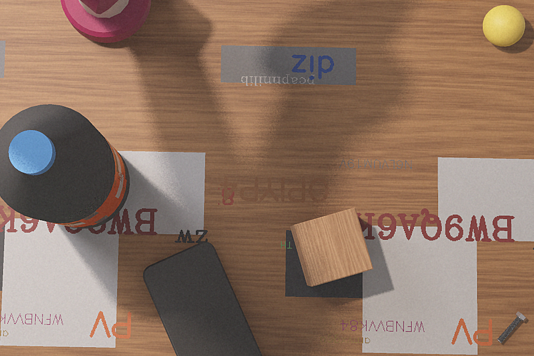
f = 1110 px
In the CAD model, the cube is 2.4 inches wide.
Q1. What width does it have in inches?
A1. 2.4 inches.

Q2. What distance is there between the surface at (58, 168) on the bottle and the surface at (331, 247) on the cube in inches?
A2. 12.3 inches.

